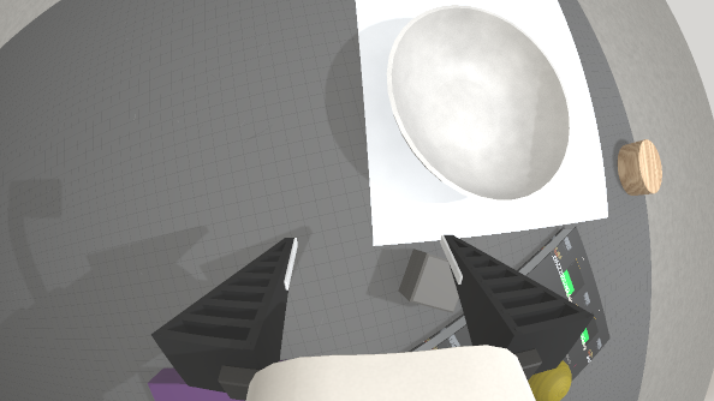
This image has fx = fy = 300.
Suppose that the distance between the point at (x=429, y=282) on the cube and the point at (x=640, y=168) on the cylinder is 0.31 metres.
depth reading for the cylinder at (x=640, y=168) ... 0.25 metres.
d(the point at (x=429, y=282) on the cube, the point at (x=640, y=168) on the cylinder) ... 0.31 metres.
